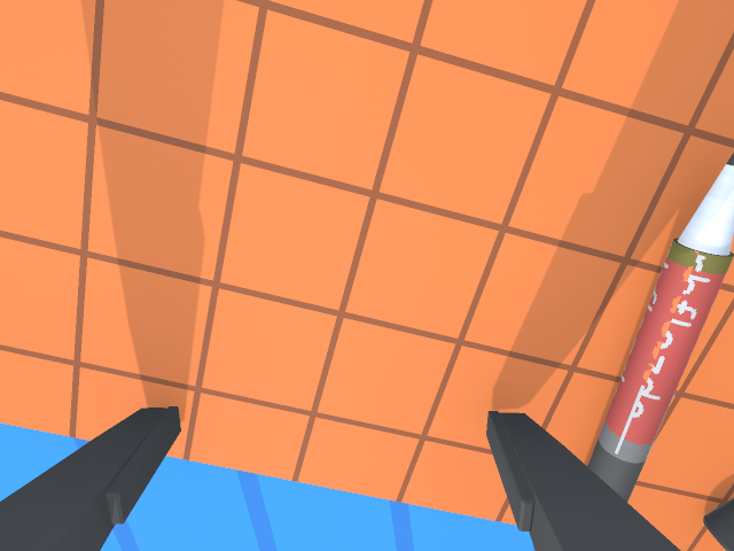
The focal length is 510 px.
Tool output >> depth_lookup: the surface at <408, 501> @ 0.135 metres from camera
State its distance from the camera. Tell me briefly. 0.135 metres.
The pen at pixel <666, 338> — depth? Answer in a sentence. It's 0.106 metres away.
